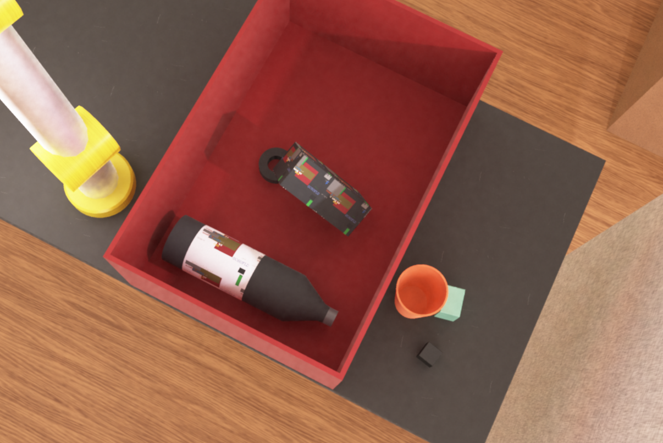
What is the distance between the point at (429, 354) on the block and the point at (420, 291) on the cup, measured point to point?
0.4 feet or so.
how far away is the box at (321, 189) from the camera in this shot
Roughly 4.2 feet.
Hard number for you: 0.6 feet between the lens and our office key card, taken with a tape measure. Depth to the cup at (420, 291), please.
Depth: 4.6 feet.
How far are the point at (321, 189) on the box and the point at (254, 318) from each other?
They're about 0.9 feet apart.
